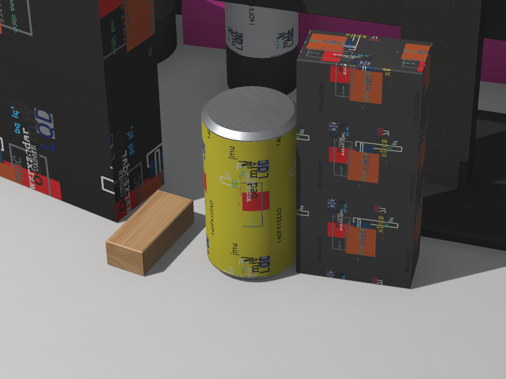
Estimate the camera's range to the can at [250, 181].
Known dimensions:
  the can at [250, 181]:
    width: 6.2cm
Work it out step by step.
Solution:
Actual size ≈ 6.2 cm (from the question)
Edge pixels: (204, 183), (295, 183)
Size in the image = 295 - 204 = 91 px
Focal length ≈ 1470 px
Depth = focal length · actual size / size in the image = 1470 · 6.2 / 91 = 100.2 cm
